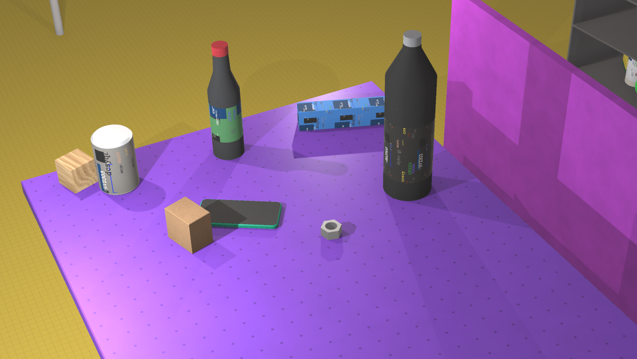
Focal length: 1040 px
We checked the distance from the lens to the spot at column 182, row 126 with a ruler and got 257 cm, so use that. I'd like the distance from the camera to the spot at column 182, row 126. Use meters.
2.57 m
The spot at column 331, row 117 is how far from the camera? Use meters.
About 1.64 m
